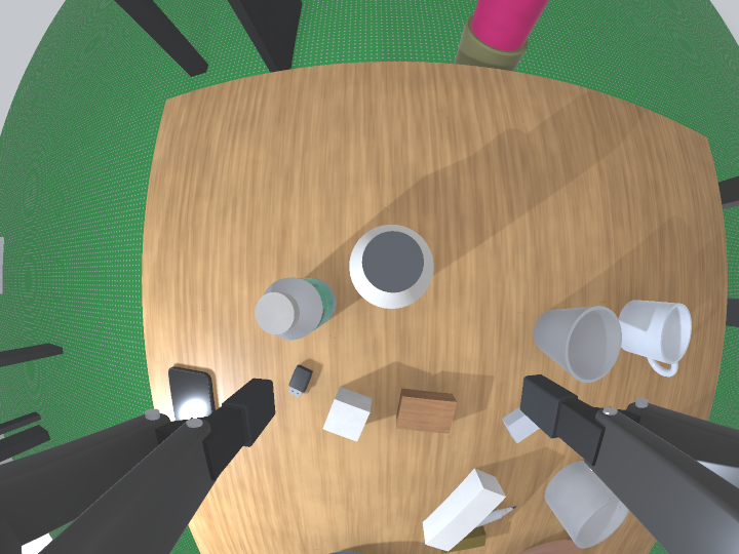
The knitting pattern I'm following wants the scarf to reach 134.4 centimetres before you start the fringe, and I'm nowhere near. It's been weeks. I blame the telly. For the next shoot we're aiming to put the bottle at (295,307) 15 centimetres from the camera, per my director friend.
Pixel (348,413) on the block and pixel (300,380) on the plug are 6.6 centimetres apart.
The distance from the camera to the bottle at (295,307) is 20.9 centimetres.
